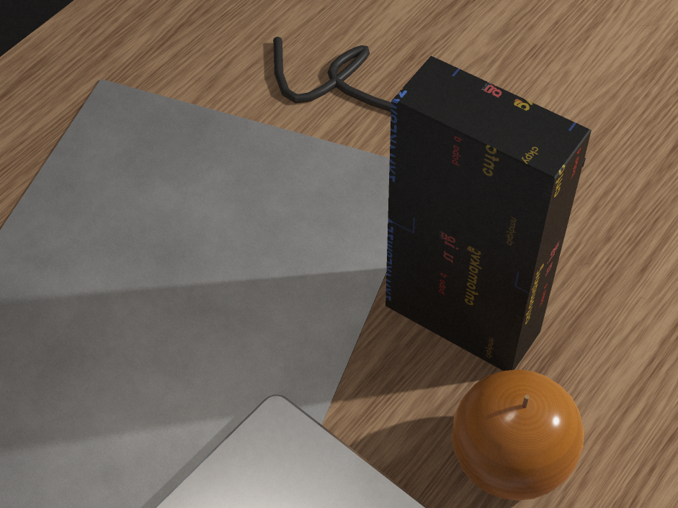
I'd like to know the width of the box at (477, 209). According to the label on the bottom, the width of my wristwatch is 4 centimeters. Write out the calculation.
Depth ≈ 58.5 cm
Opposite edges: (389, 193), (563, 237)
Size in the image = sqrt((563 - 389)^2 + (237 - 193)^2) = 179 px
Focal length ≈ 1110 px
True size = depth * size in the image / focal length = 58.5 * 179 / 1110 = 9.4 cm
